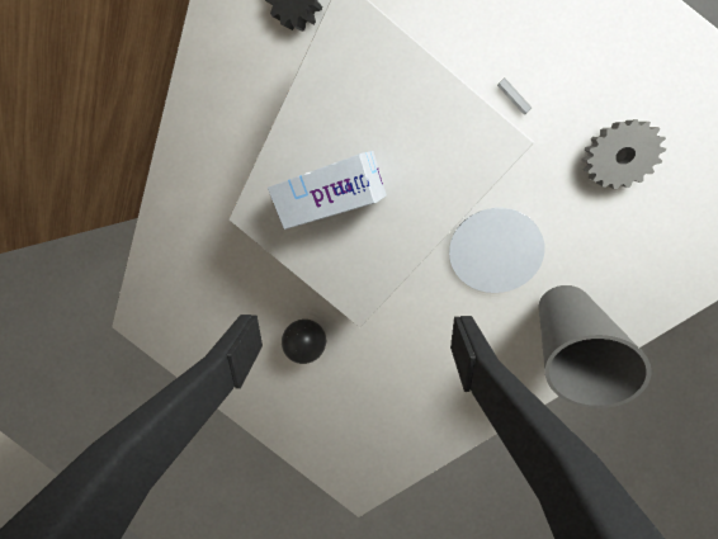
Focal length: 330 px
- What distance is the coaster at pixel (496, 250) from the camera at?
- 339 millimetres
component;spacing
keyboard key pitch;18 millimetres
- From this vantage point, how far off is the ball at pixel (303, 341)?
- 410 millimetres
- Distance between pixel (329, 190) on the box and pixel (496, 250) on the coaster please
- 196 millimetres
